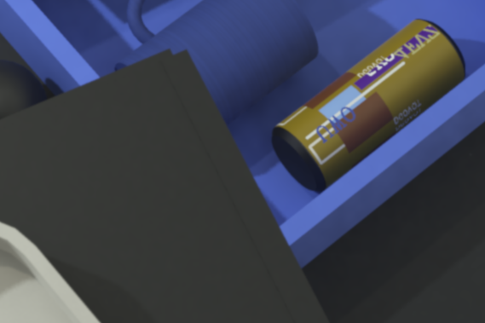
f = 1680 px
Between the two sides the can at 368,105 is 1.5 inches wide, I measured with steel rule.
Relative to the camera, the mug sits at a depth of 31.7 inches.
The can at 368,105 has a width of 1.5 inches.
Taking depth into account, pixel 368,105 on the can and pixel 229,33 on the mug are 3 inches apart.
